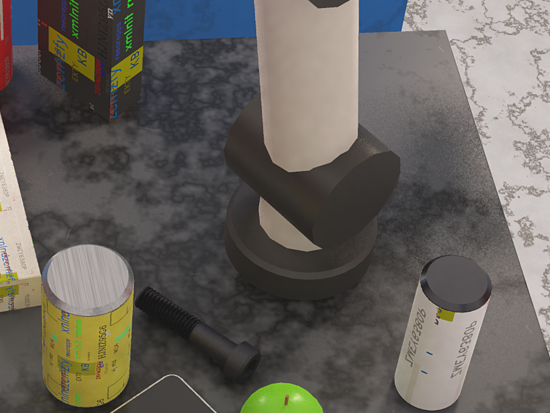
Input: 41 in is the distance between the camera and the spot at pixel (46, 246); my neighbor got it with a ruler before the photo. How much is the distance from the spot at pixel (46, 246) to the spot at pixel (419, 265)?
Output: 9.2 in
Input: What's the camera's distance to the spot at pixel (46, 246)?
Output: 41 in
